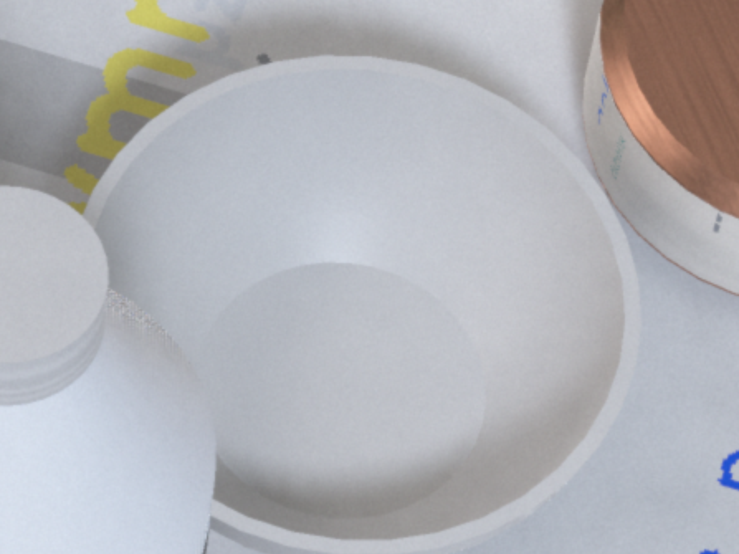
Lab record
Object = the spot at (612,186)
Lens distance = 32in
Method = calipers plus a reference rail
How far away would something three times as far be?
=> 96in
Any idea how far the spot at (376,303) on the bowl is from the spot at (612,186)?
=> About 1.8in
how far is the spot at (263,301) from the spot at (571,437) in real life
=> About 2.5in
